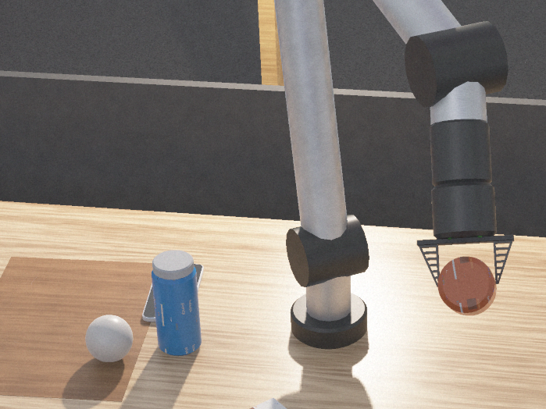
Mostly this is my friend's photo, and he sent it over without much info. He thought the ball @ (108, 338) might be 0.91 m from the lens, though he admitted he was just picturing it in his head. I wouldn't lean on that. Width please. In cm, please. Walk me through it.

Distance from the camera ~ 230.5 cm
Edge pixels: (92, 355), (126, 321)
Span in the image = sqrt((126 - 92)**2 + (355 - 321)**2) = 48 px
Focal length ~ 1650 px
Physical span = distance from the camera * span in the image / focal length = 230.5 * 48 / 1650 = 6.7 cm
